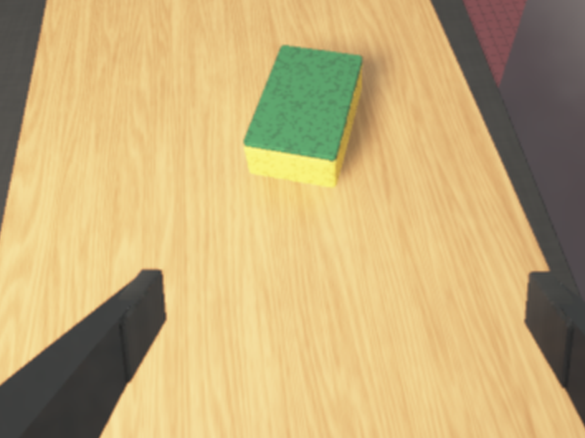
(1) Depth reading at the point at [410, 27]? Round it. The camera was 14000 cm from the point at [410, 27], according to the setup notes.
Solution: It looks closer to 50 cm, so I'd double-check that 14000 cm.
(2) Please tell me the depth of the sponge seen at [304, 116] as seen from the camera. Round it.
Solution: 40 cm.
